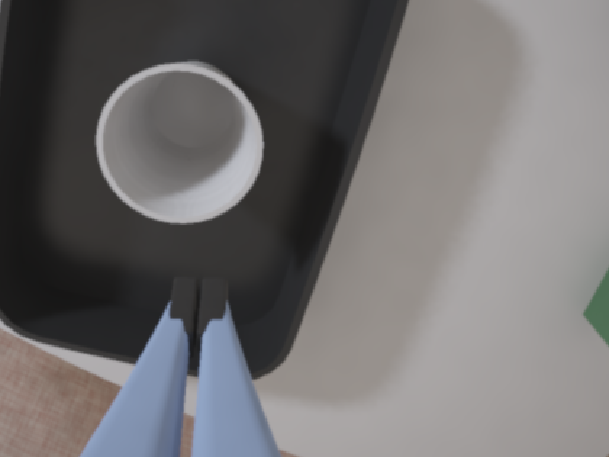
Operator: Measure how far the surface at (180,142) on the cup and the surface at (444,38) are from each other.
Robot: About 172 millimeters apart.
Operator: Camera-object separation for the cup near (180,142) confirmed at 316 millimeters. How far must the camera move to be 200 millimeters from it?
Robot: Going by the figure you gave, it's 116 millimeters.
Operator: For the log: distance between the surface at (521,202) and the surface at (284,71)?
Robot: 190 millimeters
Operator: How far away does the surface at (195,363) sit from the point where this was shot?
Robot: 337 millimeters.
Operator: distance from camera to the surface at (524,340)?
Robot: 426 millimeters from the camera.
